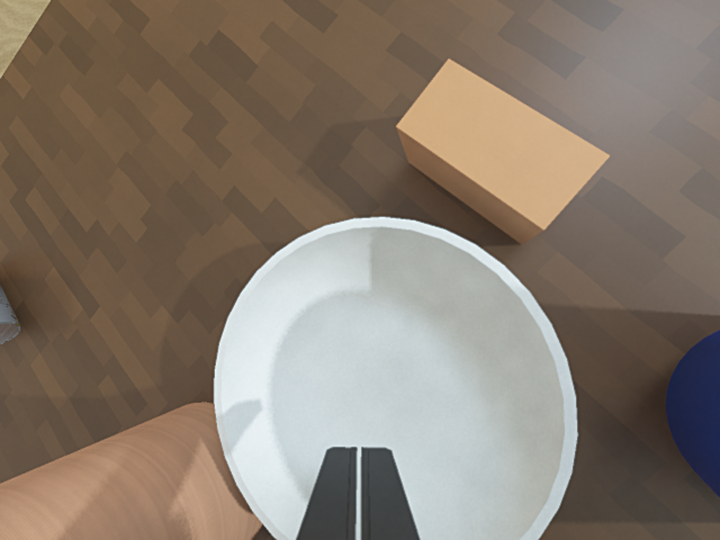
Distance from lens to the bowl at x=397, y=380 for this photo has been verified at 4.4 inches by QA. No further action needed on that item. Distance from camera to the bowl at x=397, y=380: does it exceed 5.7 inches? no
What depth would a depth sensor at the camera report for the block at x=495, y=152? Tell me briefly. That's 3.4 inches.
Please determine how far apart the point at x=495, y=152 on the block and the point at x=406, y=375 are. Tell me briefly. Straight line: 2.9 inches.
